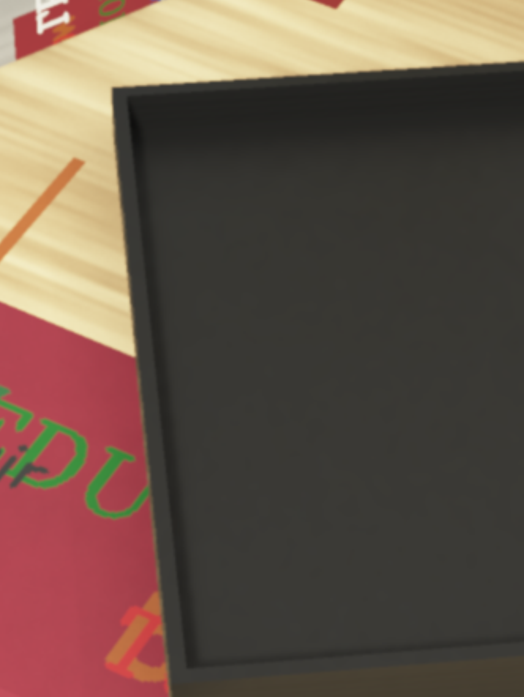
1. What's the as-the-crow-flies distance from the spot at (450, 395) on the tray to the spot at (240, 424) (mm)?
Somewhere around 38 millimetres.
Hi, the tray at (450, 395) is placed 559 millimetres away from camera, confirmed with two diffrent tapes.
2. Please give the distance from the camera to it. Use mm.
559 millimetres.
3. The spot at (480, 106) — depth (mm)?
609 millimetres.
